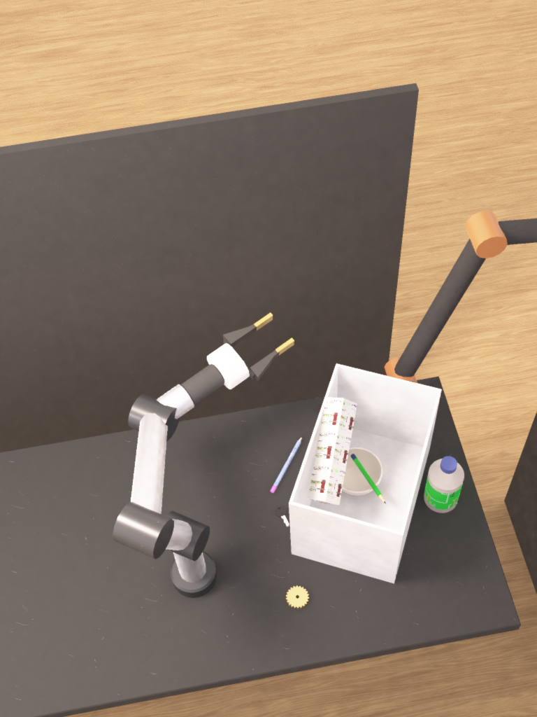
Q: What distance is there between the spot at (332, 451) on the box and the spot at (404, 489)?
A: About 0.25m
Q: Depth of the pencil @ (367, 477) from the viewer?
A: About 1.88m
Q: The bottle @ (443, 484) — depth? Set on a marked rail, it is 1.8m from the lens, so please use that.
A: 1.8m
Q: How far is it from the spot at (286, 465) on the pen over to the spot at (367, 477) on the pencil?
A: About 0.17m
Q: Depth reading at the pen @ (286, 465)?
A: About 1.95m
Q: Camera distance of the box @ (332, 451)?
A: About 1.74m
